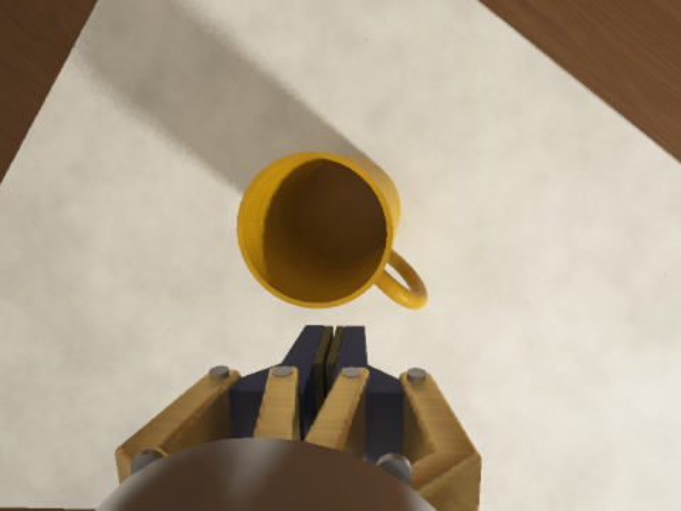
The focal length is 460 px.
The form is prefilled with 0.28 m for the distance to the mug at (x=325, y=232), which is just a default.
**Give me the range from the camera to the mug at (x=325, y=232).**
Maybe 0.343 m.

